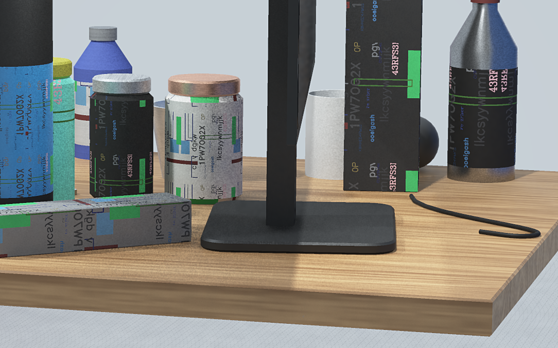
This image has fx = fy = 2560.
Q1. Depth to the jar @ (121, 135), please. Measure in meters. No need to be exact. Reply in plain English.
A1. The jar @ (121, 135) has a depth from the camera of 2.4m.

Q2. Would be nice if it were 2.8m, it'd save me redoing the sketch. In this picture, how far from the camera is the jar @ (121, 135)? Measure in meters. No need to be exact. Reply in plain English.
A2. Relative to the camera, the jar @ (121, 135) sits at a depth of 2.4m.

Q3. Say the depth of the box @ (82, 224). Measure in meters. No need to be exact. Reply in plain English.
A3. The distance between the lens and the box @ (82, 224) is 2.2m.

